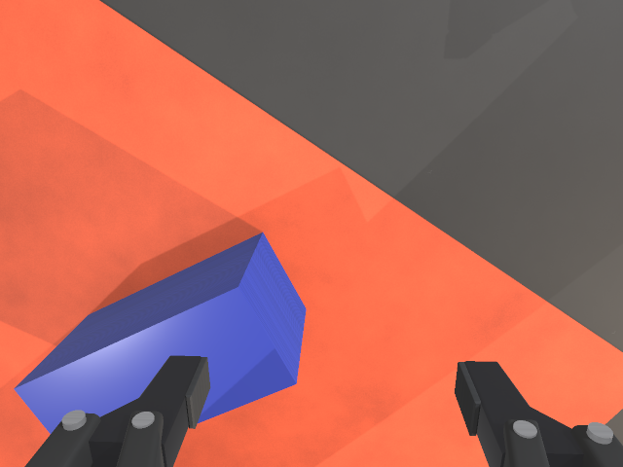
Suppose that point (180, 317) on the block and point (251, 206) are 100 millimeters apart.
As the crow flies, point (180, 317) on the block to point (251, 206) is 100 millimeters.
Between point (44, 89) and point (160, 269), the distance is 141 millimeters.
